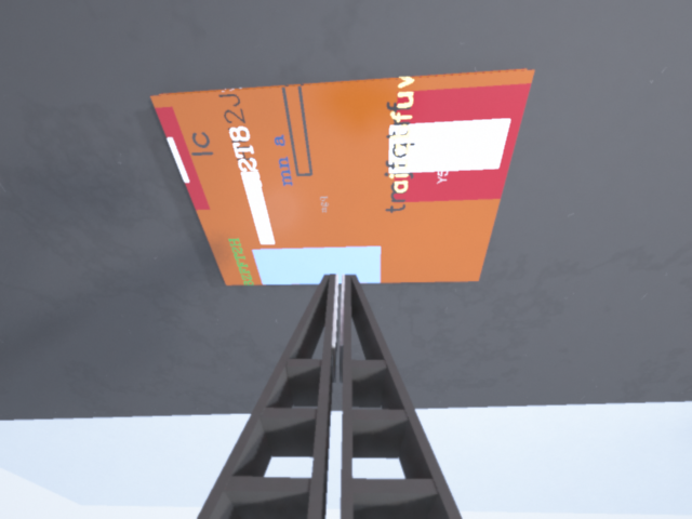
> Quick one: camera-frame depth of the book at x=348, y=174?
18 cm.
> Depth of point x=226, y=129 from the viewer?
16.8 cm.
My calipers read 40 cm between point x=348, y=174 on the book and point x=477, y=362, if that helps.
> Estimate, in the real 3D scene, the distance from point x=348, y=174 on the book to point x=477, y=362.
40 cm.
